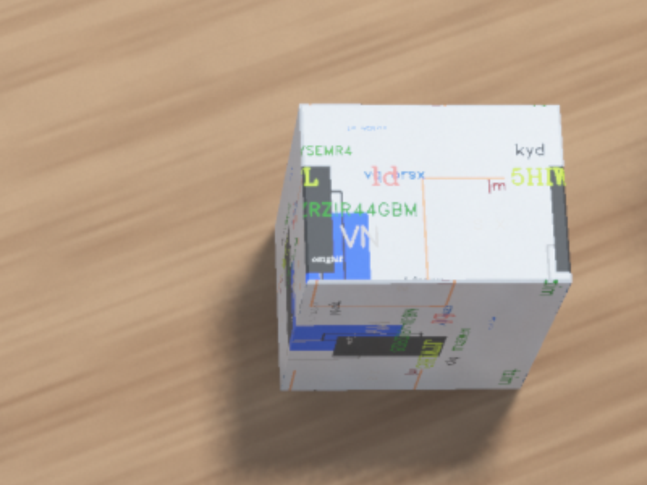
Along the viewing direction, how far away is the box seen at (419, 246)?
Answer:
31.8 in
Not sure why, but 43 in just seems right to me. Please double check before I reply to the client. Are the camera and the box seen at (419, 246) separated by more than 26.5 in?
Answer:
yep
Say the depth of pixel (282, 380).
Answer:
34.7 in
